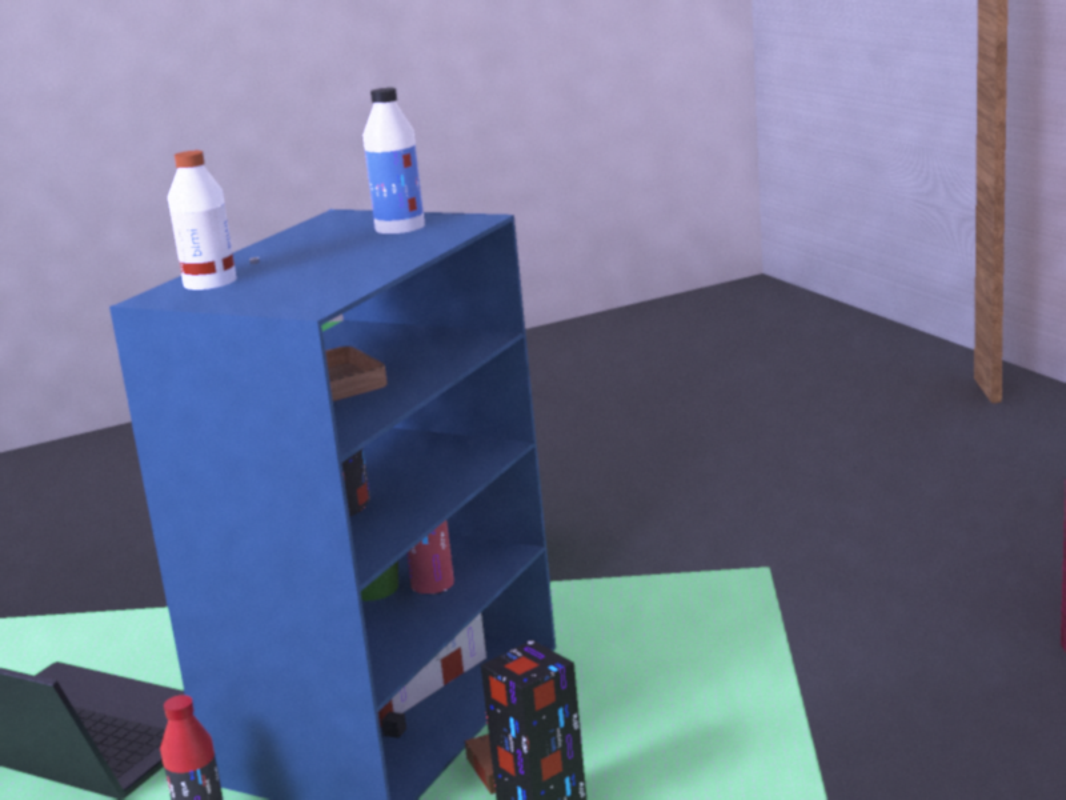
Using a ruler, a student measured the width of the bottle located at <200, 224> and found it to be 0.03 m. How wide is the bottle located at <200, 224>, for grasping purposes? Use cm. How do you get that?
Physical span = 3.0 cm (given)
So the width is 3.0 cm.
